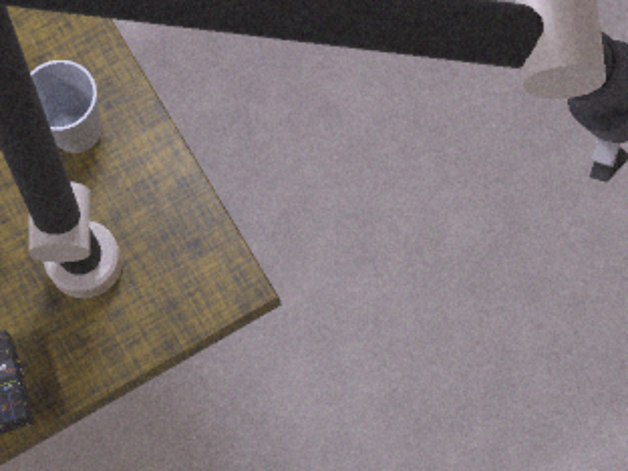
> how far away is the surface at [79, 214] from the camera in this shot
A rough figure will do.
Approximately 159 cm
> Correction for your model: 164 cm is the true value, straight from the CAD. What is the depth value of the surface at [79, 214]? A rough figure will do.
164 cm
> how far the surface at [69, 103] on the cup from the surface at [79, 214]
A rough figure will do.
Approximately 24 cm
